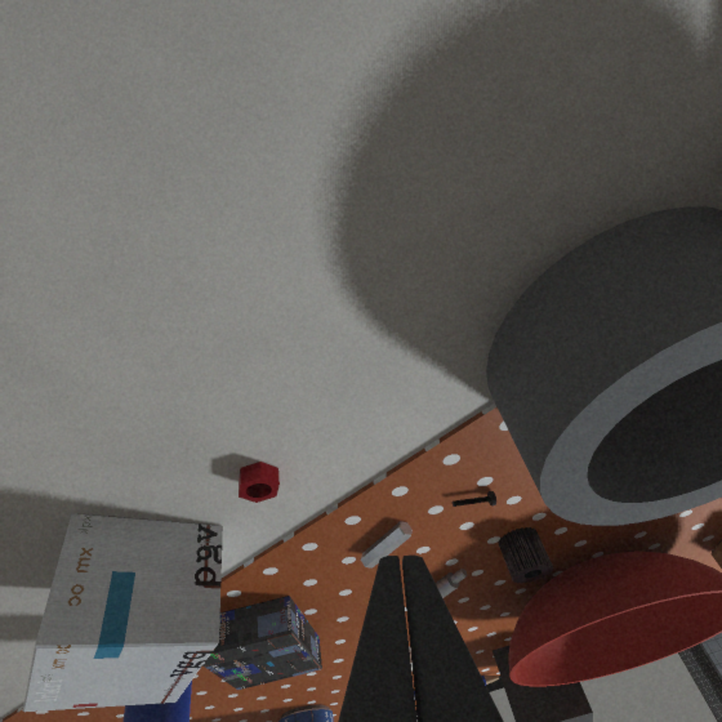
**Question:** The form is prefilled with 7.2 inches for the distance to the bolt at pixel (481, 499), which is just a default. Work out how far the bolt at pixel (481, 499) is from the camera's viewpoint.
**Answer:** approximately 9.8 inches

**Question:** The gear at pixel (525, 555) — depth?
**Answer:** approximately 10.9 inches

